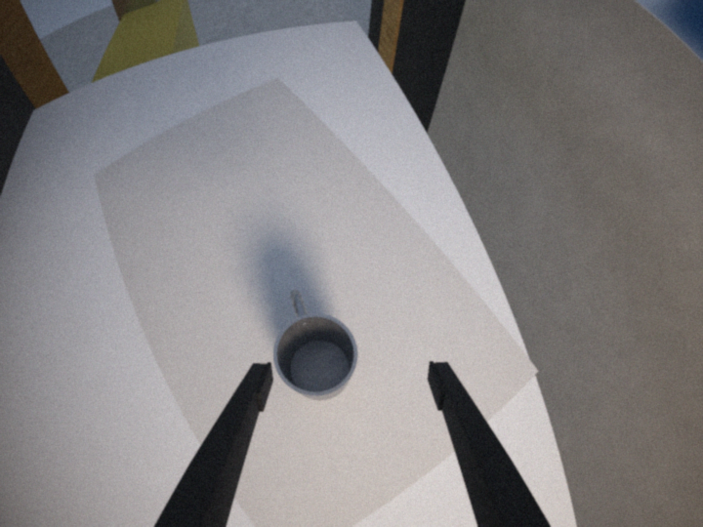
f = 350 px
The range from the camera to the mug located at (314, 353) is 0.354 m.
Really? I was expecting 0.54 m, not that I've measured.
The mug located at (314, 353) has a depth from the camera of 0.354 m.
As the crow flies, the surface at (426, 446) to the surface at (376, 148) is 0.388 m.
